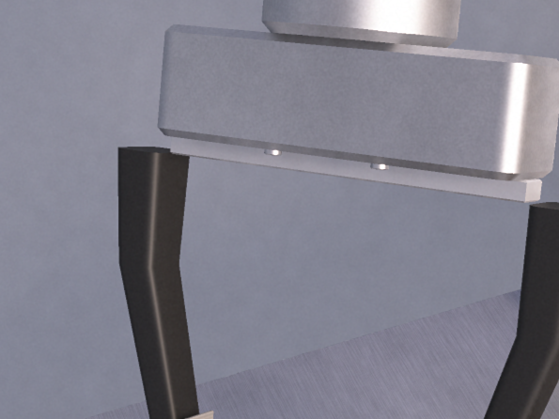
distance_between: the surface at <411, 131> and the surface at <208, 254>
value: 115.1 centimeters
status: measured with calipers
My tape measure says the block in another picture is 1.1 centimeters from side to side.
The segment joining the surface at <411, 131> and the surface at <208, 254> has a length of 115.1 centimeters.
